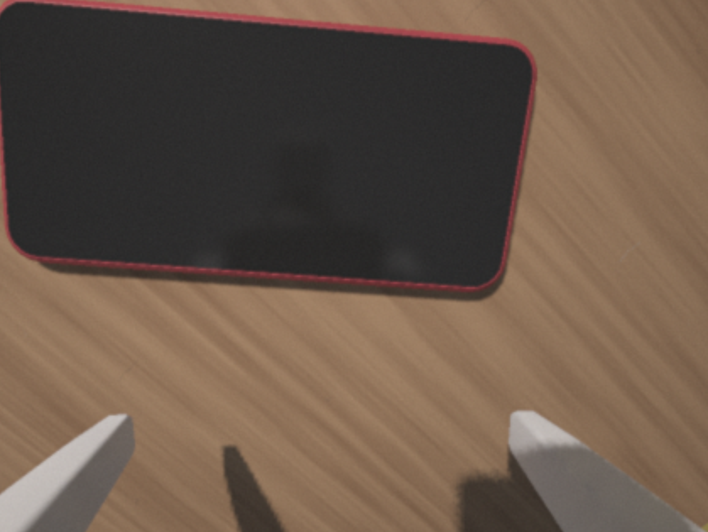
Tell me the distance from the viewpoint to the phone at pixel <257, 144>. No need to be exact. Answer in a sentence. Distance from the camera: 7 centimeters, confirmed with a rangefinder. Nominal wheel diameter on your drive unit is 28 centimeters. The phone at pixel <257, 144> is at a depth of 7 centimeters.
